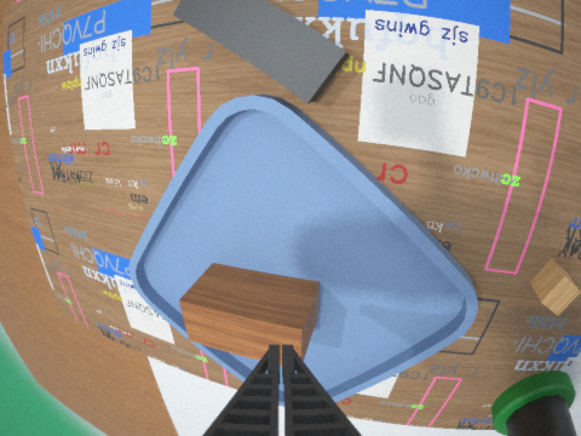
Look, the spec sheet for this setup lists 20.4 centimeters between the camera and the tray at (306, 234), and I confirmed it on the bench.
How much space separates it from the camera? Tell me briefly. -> The depth at the tray at (306, 234) is 20.4 centimeters.
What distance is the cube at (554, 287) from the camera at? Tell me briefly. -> The depth at the cube at (554, 287) is 14.8 centimeters.
